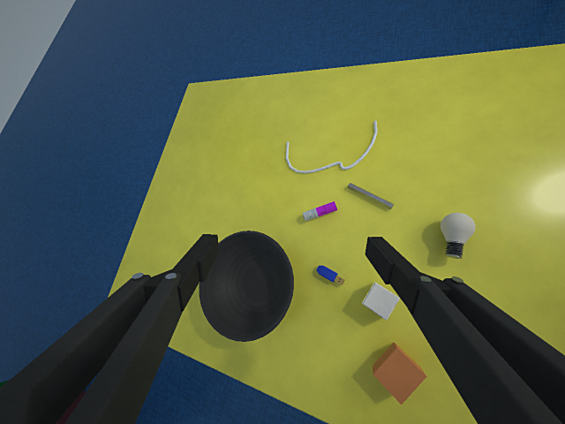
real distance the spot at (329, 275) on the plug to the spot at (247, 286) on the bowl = 12.7cm
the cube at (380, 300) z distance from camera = 25.9cm
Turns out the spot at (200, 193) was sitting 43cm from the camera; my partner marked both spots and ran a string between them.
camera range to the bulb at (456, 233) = 25.4cm
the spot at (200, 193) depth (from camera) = 43cm
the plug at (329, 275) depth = 30.2cm
